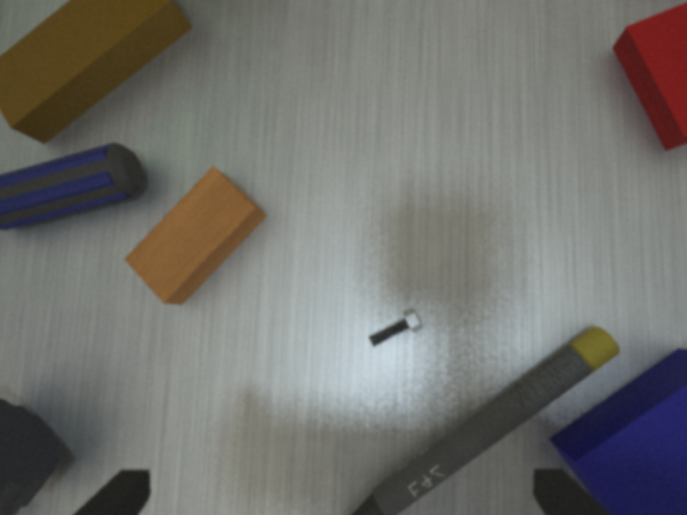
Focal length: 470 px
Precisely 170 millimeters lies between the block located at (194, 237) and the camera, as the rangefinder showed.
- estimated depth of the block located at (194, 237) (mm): 170
